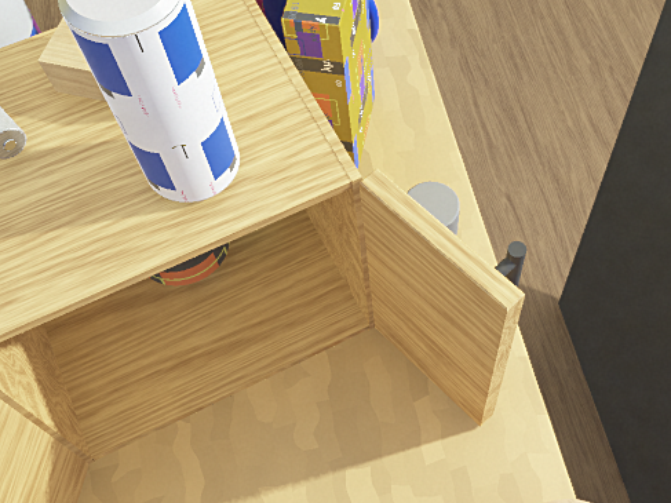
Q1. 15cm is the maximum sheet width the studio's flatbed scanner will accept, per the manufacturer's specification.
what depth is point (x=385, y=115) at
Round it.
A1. 74cm

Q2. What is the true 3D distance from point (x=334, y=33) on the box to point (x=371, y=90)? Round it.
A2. 16cm

